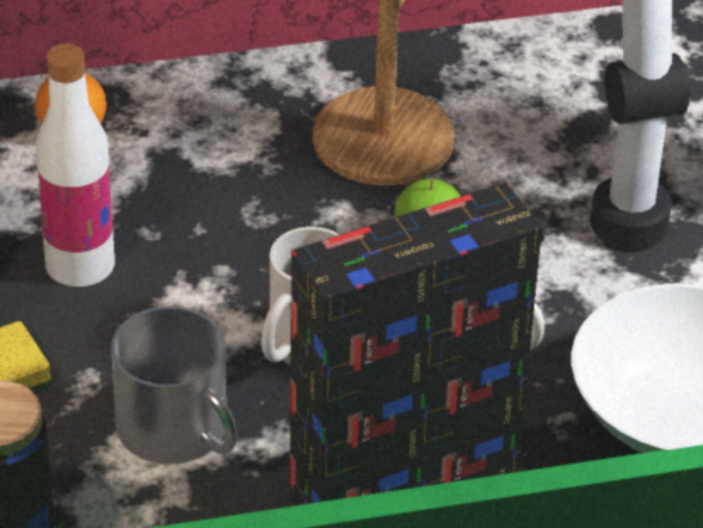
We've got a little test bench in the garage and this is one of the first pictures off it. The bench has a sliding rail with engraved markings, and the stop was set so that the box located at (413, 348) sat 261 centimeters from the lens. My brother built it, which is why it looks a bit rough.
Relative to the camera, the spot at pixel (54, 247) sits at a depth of 303 centimeters.
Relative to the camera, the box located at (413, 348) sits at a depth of 261 centimeters.
